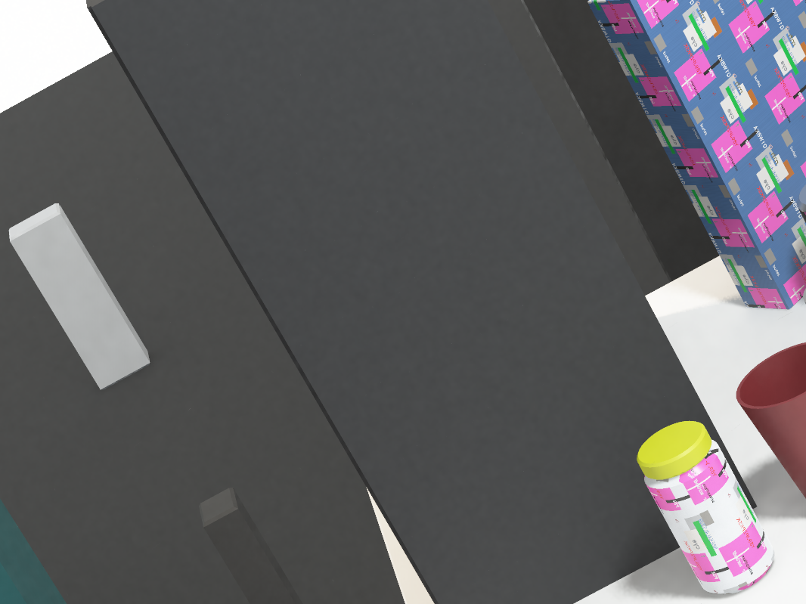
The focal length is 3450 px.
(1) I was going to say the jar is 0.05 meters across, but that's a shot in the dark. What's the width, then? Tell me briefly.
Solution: Around 0.06 meters across.
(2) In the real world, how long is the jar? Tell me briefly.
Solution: Looks like 0.13 meters.
